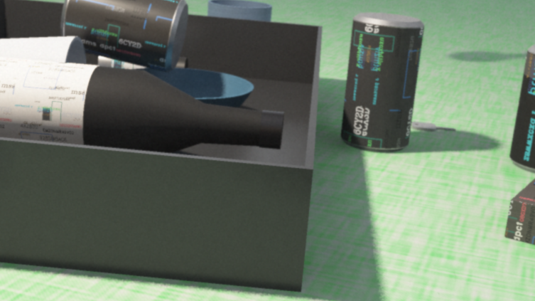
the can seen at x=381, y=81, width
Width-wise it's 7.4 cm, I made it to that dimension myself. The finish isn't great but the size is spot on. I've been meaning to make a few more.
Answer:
7.4 cm
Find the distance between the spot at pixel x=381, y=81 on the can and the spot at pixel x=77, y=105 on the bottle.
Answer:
32.1 cm
